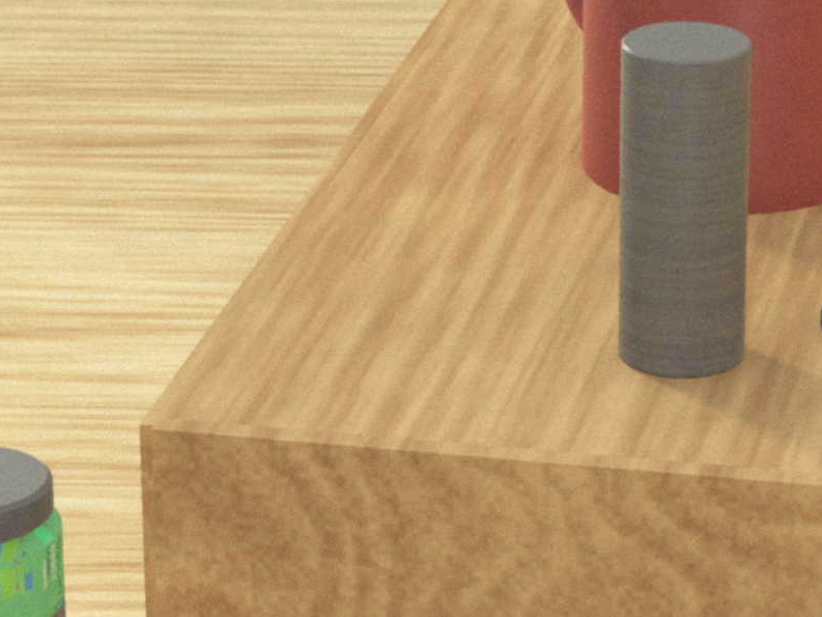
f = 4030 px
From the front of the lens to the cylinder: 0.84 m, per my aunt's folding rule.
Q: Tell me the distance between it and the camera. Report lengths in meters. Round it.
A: 0.84 m
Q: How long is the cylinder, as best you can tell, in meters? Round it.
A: 0.08 m
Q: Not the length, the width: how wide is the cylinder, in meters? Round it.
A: 0.03 m
